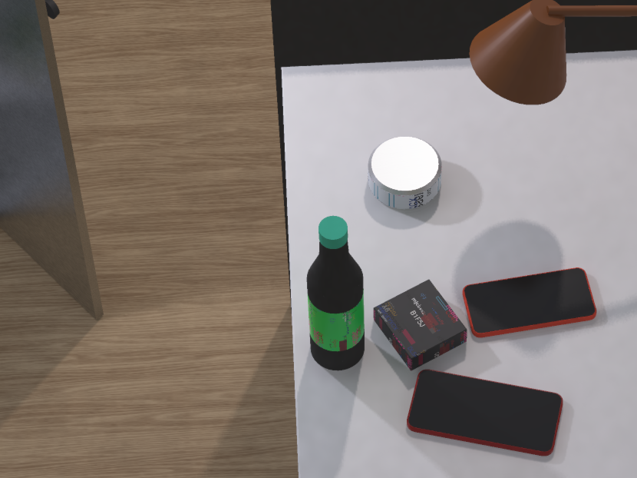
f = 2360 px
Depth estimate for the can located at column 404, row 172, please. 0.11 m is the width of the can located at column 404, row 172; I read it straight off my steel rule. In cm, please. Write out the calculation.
Physical size = 11.0 cm (given)
Edges: (368, 172), (441, 172)
Size in pixels = 441 - 368 = 73 px
Depth = focal length * physical size / size in pixels = 2360 * 11.0 / 73 = 355.6 cm
